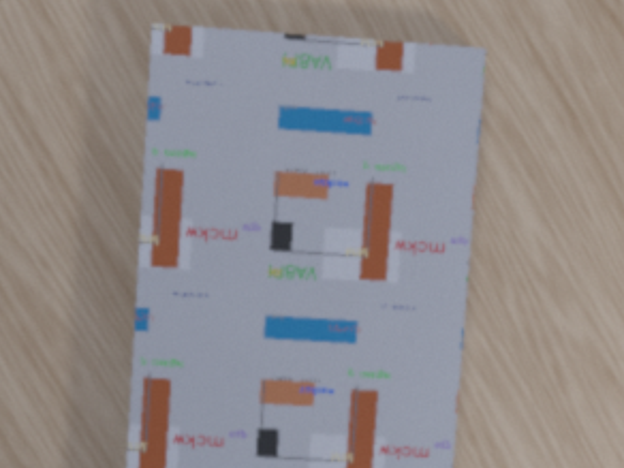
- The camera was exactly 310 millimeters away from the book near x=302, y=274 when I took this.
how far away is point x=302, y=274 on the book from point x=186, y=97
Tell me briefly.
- Straight line: 68 millimeters.
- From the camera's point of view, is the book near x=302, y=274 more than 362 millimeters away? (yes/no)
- No
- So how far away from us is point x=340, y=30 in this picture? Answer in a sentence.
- It's 319 millimeters away.
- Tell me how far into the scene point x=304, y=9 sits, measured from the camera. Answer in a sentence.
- That's 317 millimeters.
